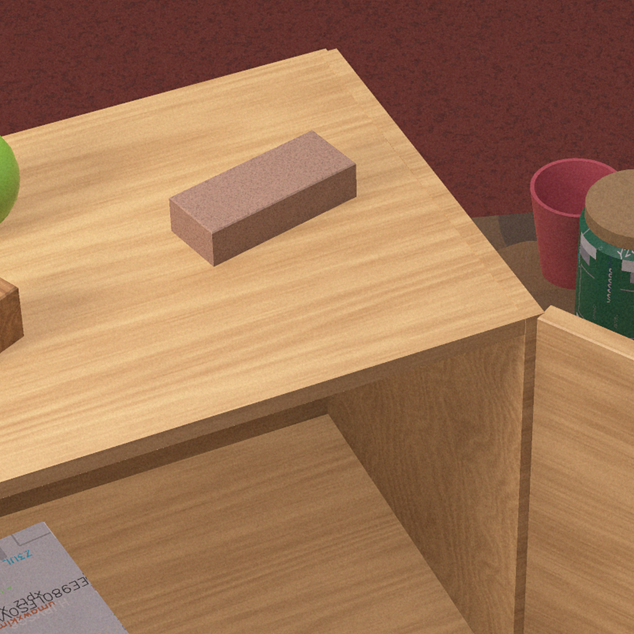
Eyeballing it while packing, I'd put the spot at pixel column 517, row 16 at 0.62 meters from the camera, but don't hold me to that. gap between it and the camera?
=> Roughly 3.62 meters.
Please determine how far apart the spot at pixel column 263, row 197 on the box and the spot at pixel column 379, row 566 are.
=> Roughly 0.34 meters.
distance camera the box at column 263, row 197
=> Roughly 1.53 meters.
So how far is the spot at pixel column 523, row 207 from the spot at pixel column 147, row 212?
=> Roughly 1.78 meters.
